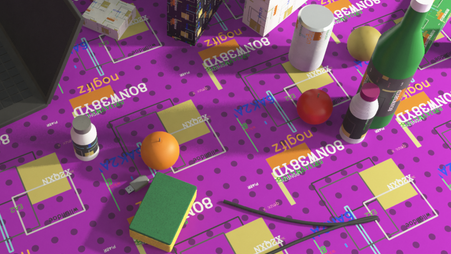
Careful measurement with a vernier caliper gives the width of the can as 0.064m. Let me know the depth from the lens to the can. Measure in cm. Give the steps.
Actual span ≈ 6.4 cm (as stated)
Opposite edges: (293, 33), (328, 42)
Apparent span = √((328 − 293)² + (42 − 33)²) = 36 px
Focal length ≈ 680 px
Depth = focal length × actual span / apparent span = 680 × 6.4 / 36 = 120.9 cm
